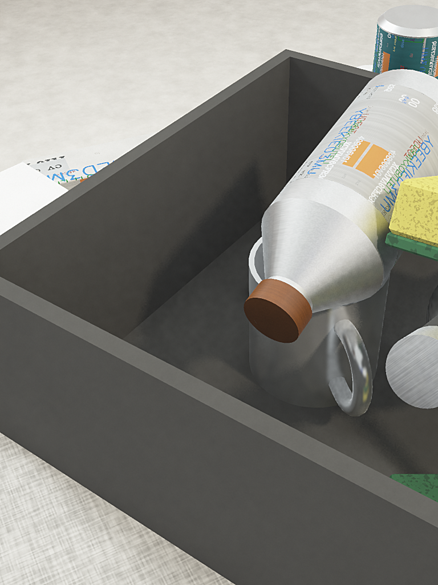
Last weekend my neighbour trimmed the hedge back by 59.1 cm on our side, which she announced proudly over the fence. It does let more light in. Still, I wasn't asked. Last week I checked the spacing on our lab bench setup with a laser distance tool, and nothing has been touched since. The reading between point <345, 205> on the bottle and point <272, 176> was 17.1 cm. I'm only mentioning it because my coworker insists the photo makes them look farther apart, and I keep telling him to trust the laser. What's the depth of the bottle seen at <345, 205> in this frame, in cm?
27.8 cm
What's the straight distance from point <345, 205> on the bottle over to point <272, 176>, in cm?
17.1 cm
